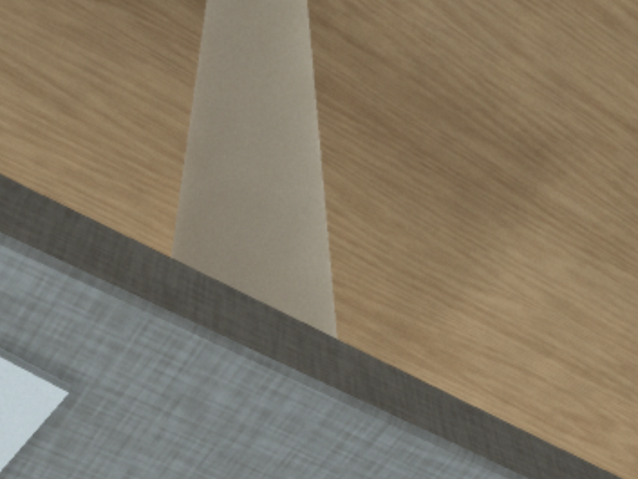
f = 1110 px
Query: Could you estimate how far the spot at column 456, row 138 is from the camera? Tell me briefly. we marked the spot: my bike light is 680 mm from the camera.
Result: 1170 mm or so.
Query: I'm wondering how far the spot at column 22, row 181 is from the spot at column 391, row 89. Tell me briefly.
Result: About 386 mm apart.
